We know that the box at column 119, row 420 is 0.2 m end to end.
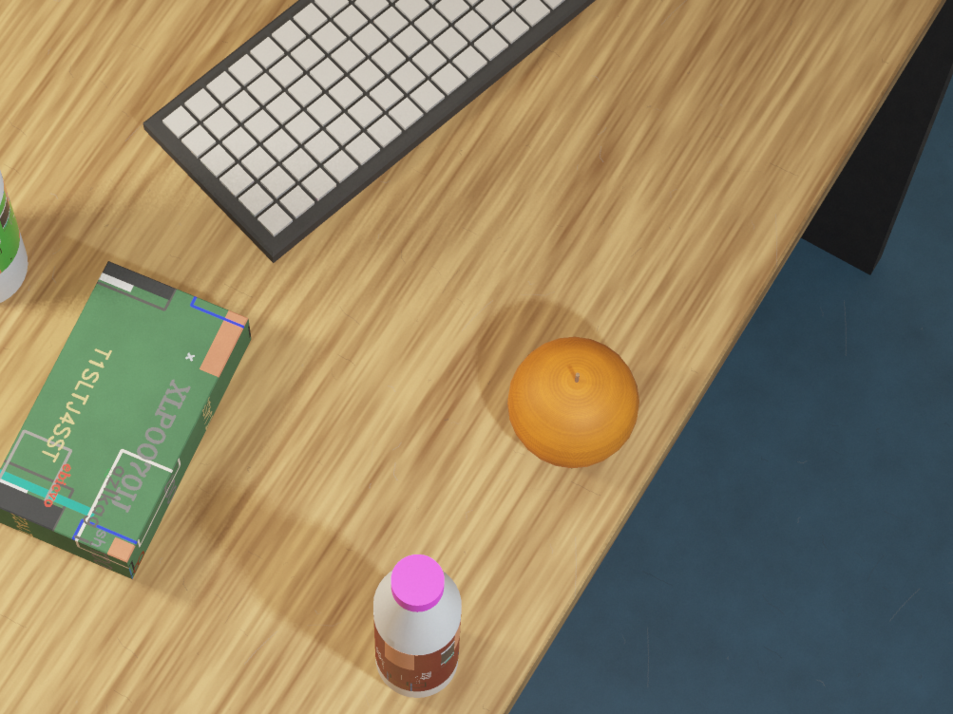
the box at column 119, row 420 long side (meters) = 0.2
